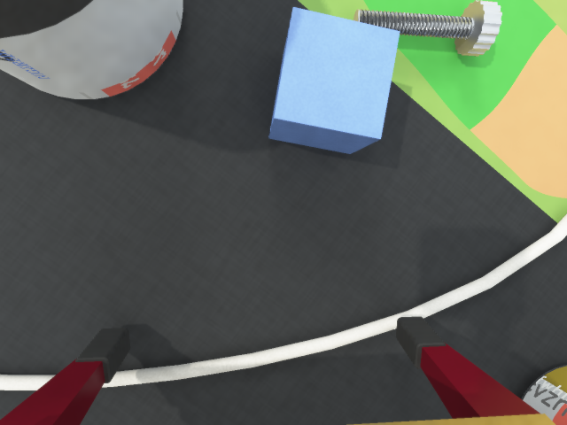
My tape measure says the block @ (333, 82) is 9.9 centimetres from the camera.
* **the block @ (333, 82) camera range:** 9.9 centimetres
